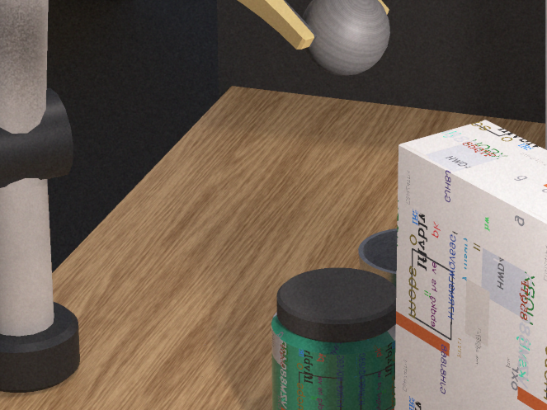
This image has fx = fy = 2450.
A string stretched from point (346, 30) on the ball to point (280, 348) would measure 0.406 m.
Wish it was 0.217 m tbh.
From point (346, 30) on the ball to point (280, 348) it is 0.406 m.
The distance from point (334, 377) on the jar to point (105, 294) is 0.318 m.
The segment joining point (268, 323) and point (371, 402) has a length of 0.232 m.
